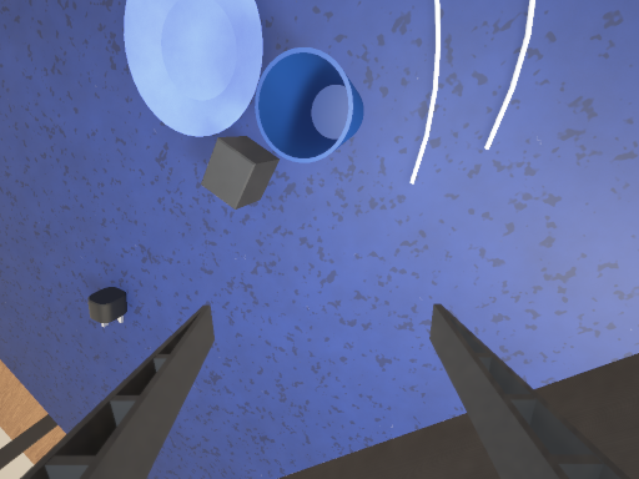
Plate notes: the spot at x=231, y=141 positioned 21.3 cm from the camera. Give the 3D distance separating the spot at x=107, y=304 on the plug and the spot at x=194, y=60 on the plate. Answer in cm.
about 25.6 cm
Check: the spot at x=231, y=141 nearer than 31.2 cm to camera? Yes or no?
yes
